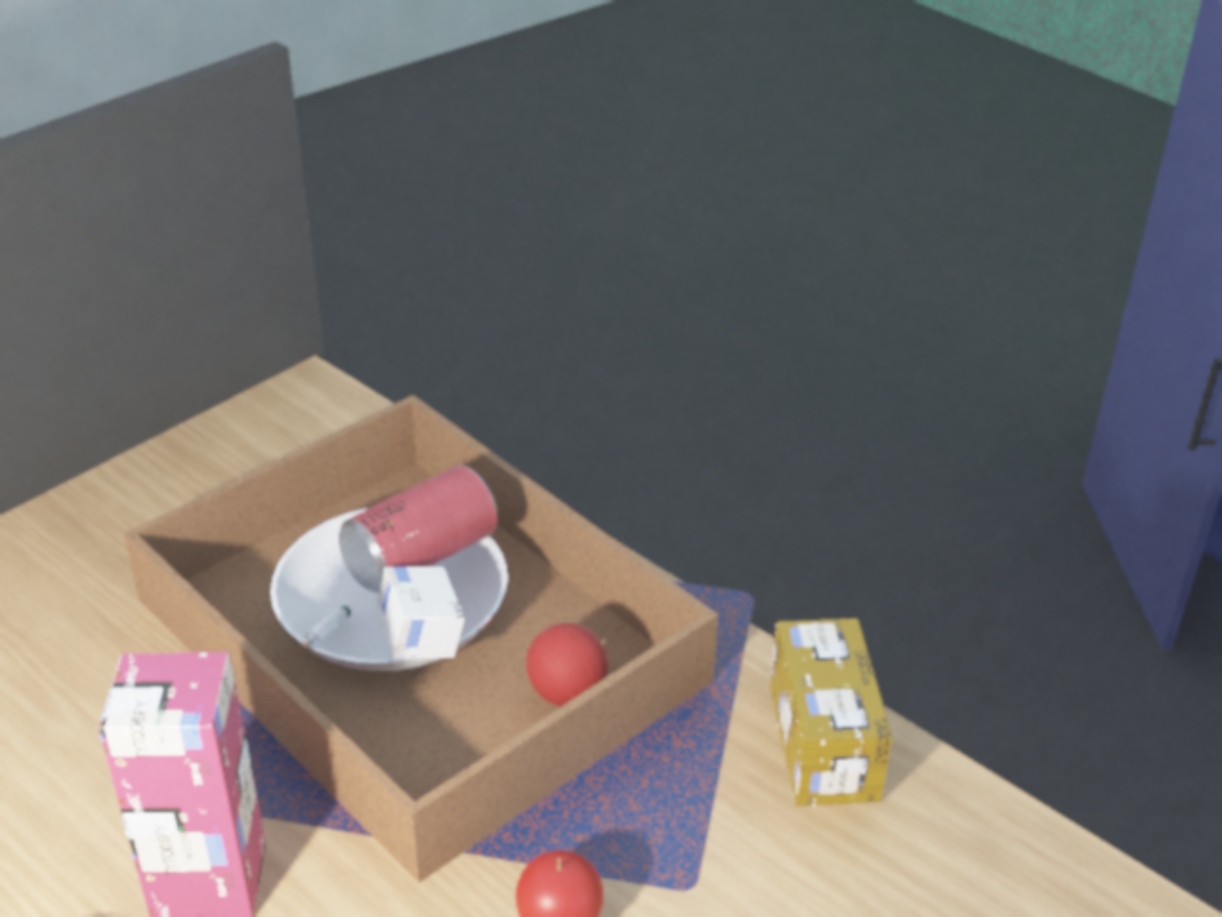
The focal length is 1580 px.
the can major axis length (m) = 0.13
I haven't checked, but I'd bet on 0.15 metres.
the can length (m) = 0.13
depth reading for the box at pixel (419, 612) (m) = 1.22
